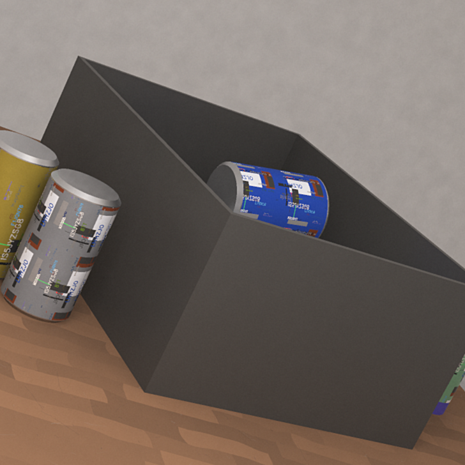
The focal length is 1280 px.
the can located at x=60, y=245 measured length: 13.2 cm.
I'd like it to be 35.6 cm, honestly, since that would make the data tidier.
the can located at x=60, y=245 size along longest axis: 13.2 cm.
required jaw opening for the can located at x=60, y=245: 6.5 cm.
